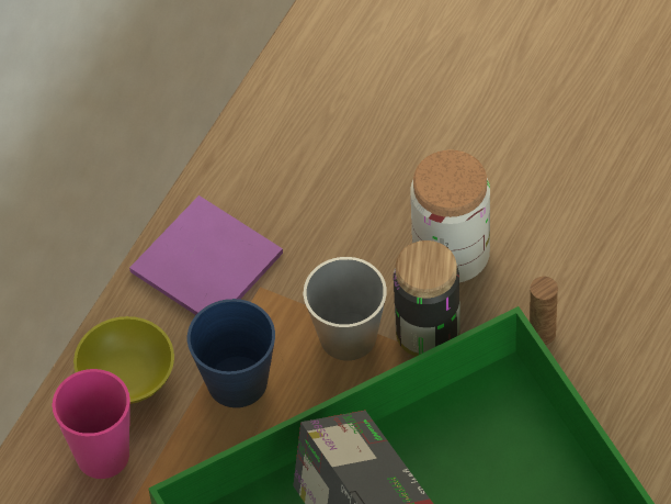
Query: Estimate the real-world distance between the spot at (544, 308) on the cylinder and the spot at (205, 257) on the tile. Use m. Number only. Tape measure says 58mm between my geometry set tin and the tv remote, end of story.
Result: 0.36
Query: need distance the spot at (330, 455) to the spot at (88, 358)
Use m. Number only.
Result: 0.34
